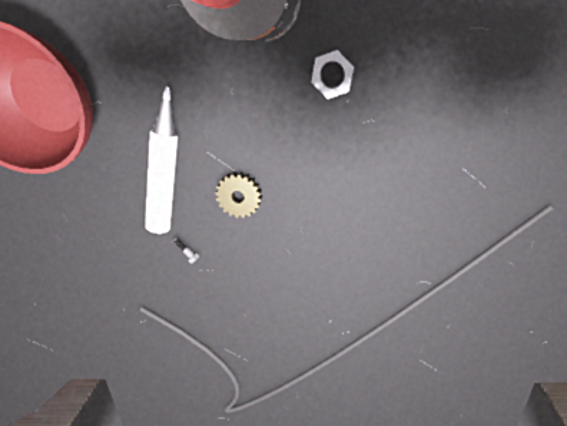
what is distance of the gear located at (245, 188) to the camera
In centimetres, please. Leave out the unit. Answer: 31.2
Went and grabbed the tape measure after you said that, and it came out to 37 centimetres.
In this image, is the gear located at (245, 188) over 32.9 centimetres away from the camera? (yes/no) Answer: yes
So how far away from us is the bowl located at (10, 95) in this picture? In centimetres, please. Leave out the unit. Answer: 37.3
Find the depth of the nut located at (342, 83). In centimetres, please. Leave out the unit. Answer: 32.3
